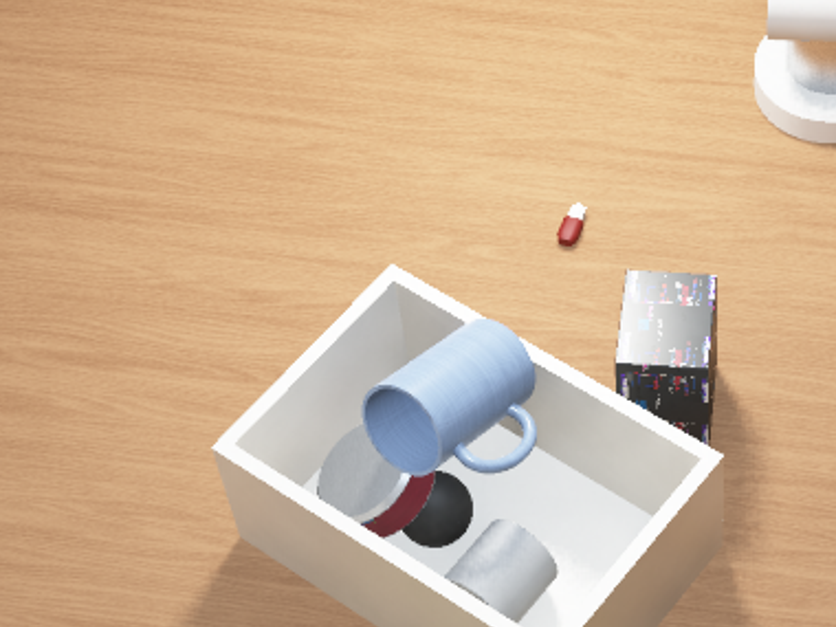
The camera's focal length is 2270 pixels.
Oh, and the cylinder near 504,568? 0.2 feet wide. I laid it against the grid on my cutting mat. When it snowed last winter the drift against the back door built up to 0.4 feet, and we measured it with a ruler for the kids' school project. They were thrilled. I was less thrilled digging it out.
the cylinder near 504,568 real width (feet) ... 0.2
